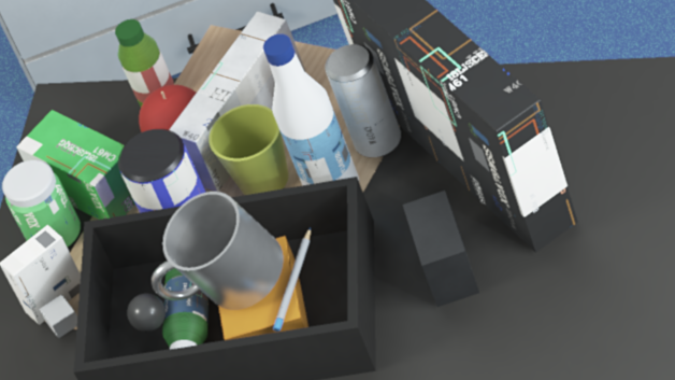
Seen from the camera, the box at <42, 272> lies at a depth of 3.19 m.
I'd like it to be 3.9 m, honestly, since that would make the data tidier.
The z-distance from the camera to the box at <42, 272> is 3.19 m.
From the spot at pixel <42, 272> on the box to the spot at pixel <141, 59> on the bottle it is 0.29 m.
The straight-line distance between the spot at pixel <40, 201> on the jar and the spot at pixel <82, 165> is 0.07 m.
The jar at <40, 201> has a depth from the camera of 3.23 m.
